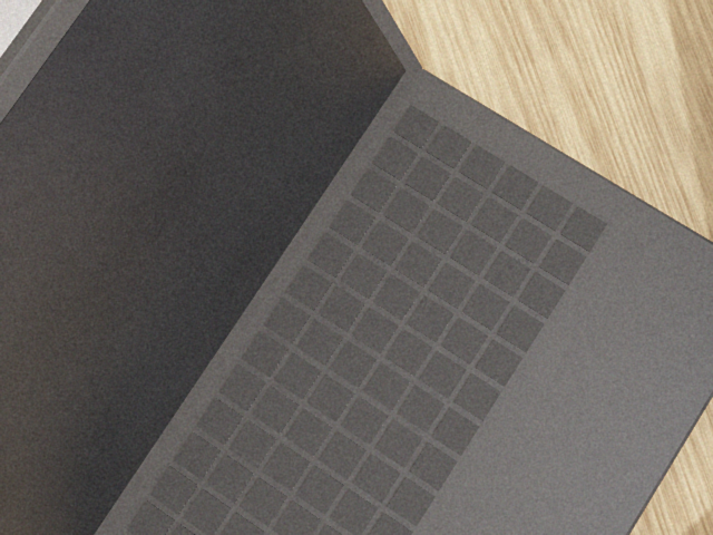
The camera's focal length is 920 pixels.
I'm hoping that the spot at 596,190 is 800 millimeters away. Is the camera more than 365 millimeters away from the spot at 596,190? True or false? True
